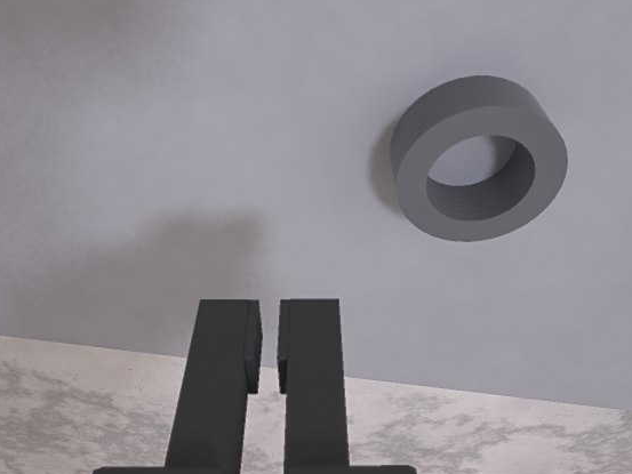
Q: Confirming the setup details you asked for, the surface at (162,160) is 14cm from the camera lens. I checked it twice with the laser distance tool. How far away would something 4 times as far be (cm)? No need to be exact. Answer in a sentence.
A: It works out to 56cm.
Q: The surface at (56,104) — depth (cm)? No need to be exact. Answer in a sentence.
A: The camera is 13cm from the surface at (56,104).
